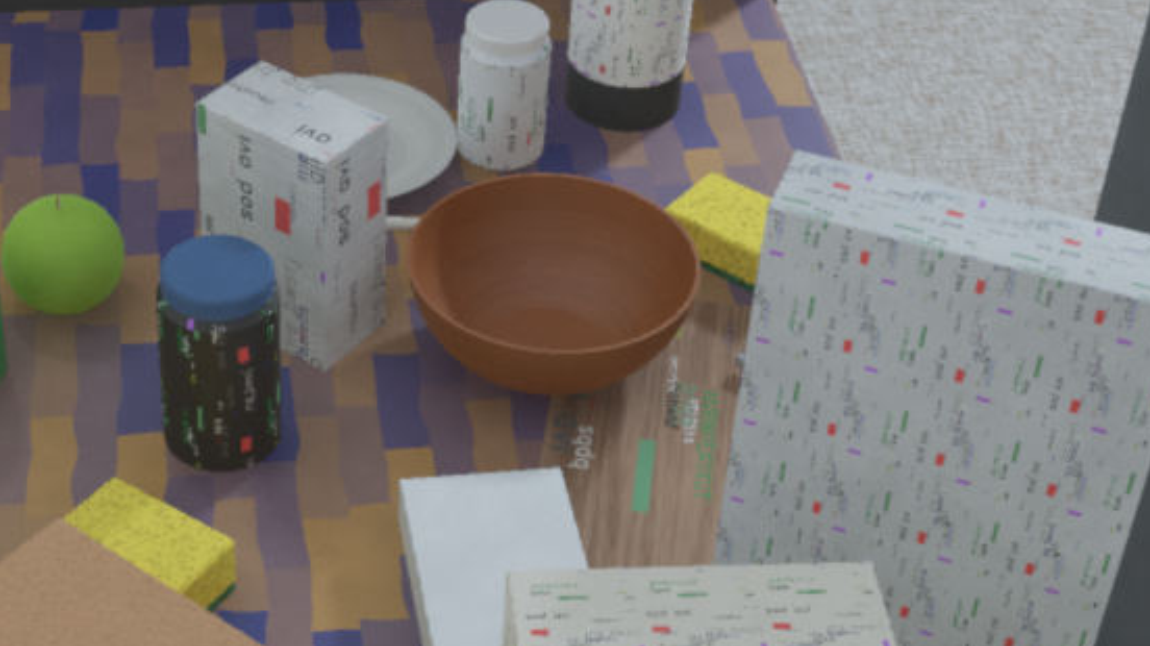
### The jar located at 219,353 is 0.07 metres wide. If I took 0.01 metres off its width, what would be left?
0.06 metres.

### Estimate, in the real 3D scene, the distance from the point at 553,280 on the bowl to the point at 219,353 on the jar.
0.29 metres.

